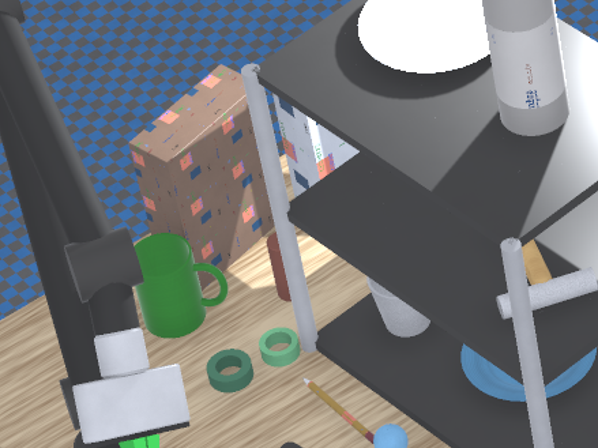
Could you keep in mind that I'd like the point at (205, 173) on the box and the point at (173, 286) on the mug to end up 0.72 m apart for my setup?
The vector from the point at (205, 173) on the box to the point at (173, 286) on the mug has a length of 0.14 m.
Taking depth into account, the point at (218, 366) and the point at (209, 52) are 1.9 m apart.
